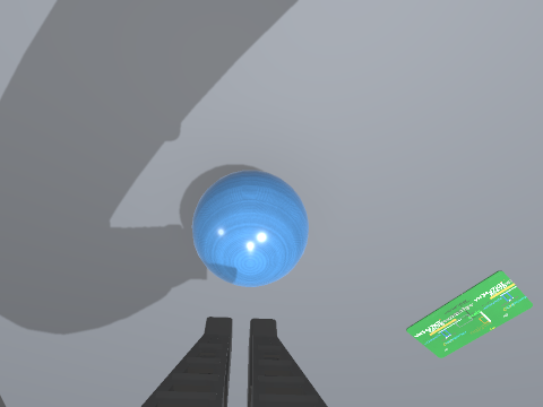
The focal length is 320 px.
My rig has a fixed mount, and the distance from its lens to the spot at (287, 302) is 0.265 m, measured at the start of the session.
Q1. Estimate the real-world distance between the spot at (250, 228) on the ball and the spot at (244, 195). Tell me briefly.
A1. 0.018 m

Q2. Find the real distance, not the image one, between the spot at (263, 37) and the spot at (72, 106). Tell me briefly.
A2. Straight line: 0.117 m.

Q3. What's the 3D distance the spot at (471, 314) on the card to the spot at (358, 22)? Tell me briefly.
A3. It comes to 0.25 m.

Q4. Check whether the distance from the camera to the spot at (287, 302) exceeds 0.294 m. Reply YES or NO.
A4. NO

